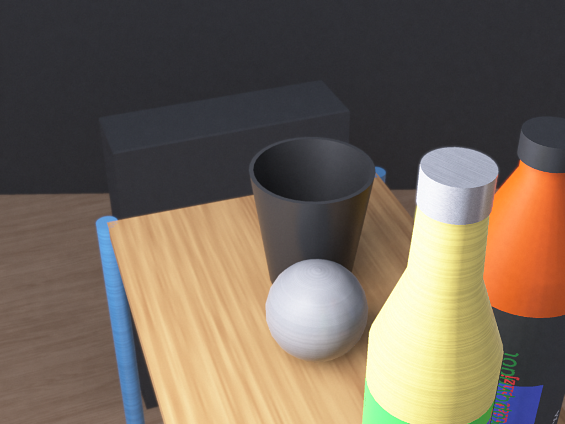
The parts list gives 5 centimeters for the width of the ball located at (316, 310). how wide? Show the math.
True span ~ 5.0 cm, as given
So the width is 5.0 cm.
